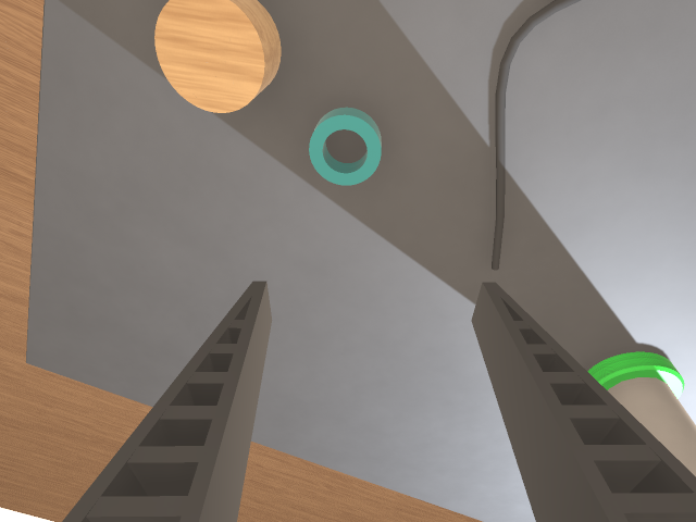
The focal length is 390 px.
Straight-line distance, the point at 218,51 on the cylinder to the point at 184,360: 35.6 cm.
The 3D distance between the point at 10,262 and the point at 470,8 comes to 199.1 cm.
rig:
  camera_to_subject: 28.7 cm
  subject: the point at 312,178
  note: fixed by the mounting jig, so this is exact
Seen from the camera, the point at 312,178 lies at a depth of 28.7 cm.
